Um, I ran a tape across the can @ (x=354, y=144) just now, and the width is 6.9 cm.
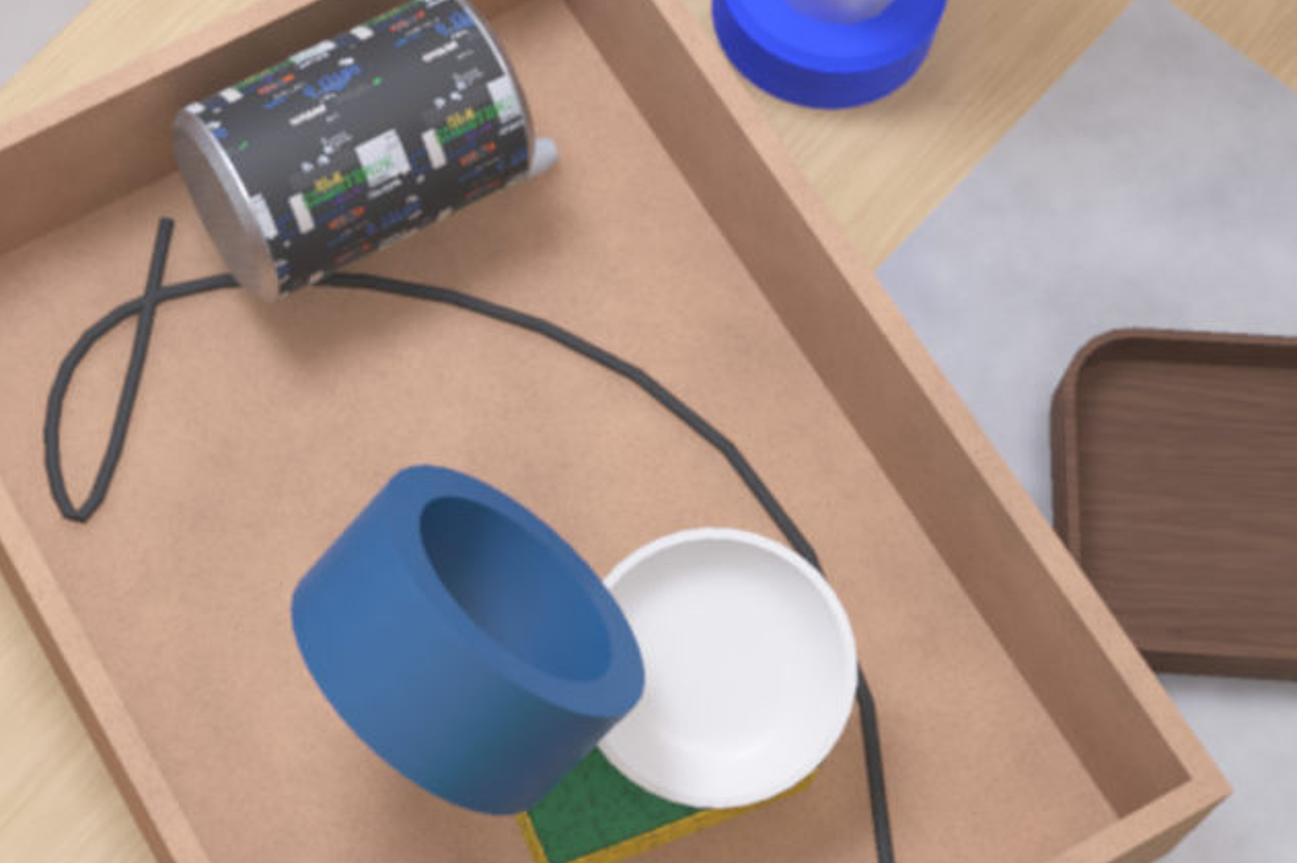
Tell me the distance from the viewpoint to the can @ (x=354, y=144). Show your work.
Actual size = 6.9 cm (your figure)
Edges: (310, 49), (403, 237)
Size in pixels = sqrt((403 - 310)^2 + (237 - 49)^2) = 210 px
Focal length ≈ 2820 px
Distance from the camera = focal length * actual size / size in pixels = 2820 * 6.9 / 210 = 92.7 cm
